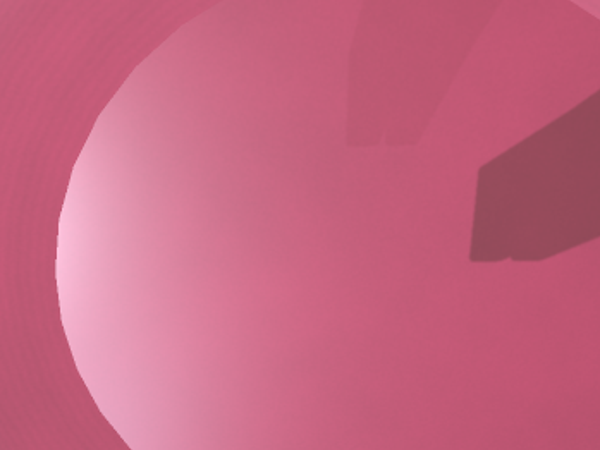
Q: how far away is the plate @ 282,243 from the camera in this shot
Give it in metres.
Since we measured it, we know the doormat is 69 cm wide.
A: 0.164 m.
